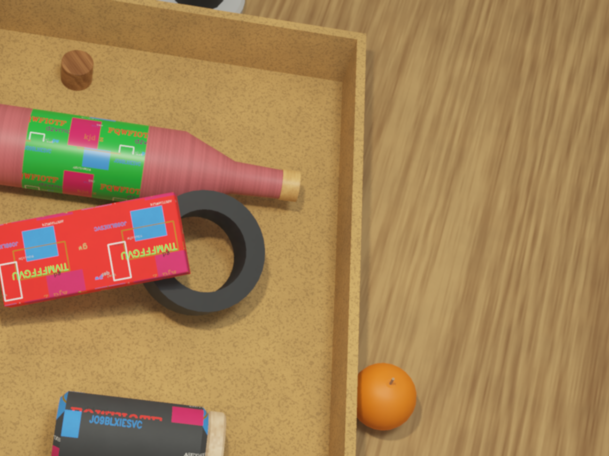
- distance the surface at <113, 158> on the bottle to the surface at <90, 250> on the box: 111 mm.
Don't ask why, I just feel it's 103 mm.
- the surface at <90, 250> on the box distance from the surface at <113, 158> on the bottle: 111 mm.
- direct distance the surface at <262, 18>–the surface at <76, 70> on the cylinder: 195 mm.
